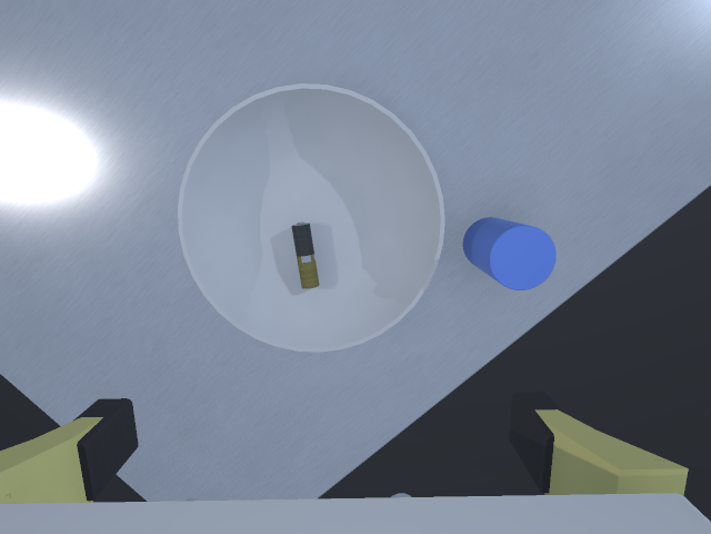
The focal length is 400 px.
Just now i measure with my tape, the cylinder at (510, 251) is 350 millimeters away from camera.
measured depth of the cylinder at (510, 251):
350 millimeters
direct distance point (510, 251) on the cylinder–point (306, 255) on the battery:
201 millimeters
